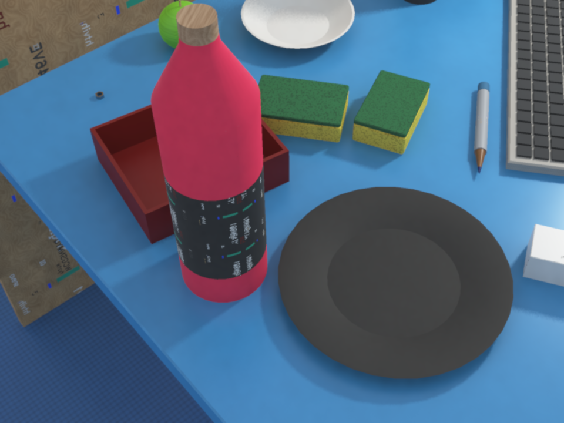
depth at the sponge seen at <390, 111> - 36.3 inches
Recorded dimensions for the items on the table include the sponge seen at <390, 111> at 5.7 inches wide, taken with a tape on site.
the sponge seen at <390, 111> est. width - 5.7 inches
